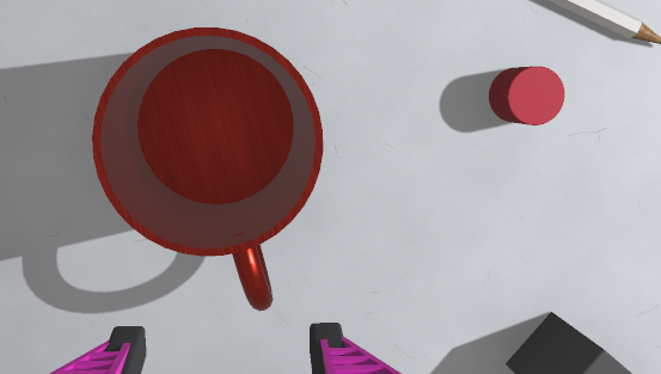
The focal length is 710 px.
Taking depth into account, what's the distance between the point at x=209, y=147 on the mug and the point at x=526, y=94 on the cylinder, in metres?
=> about 0.155 meters
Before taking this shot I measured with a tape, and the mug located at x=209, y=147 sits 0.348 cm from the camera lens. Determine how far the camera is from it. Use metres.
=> About 0.348 meters, going by the photo. Is 0.348 cm a typo?
